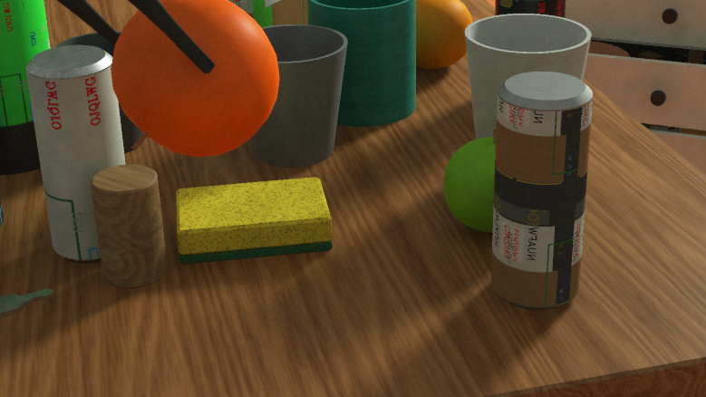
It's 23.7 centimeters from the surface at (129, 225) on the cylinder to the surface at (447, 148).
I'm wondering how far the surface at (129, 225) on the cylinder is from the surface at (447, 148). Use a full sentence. The segment joining the surface at (129, 225) on the cylinder and the surface at (447, 148) has a length of 23.7 centimeters.
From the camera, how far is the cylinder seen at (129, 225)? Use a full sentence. Relative to the camera, the cylinder seen at (129, 225) sits at a depth of 54.8 centimeters.
